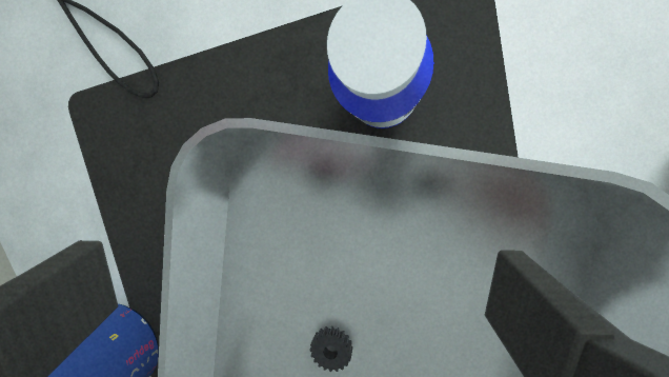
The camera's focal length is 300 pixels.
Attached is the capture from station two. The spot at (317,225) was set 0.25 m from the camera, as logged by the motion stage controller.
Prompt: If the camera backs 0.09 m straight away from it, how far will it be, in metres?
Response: That would be 0.34 m.

